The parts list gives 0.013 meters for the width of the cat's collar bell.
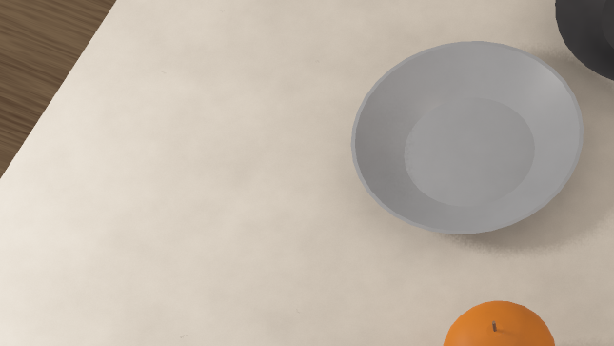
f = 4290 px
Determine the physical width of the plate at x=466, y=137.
0.17 meters
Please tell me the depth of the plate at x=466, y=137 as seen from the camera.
3.19 meters
